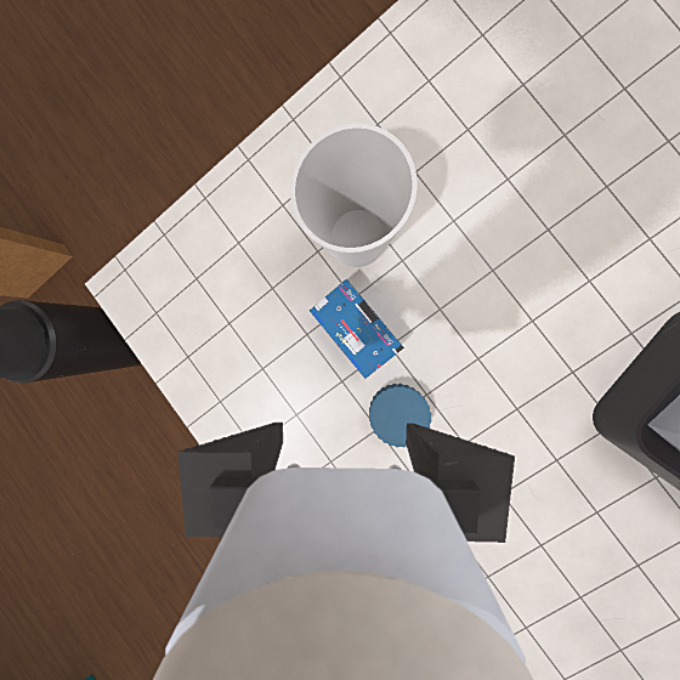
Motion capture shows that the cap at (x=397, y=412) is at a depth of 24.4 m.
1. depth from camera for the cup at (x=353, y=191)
It's about 22.6 centimetres away.
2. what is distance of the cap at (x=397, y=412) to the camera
It looks closer to 24.4 centimetres, so I'd double-check that 24.4 m.
